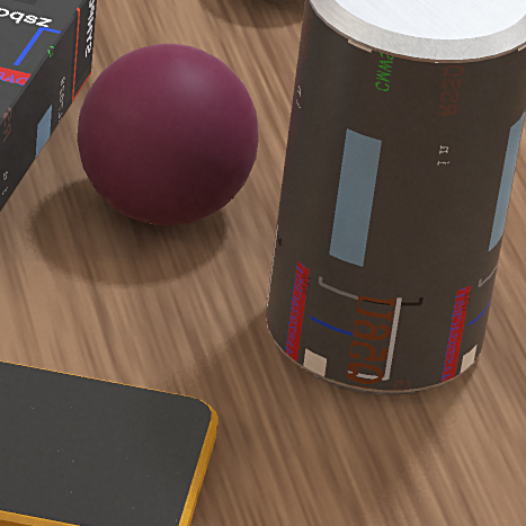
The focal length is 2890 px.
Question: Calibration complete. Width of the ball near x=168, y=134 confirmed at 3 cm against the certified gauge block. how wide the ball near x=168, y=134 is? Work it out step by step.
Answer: True size = 3.0 cm (given)
Answer: 3.0 cm
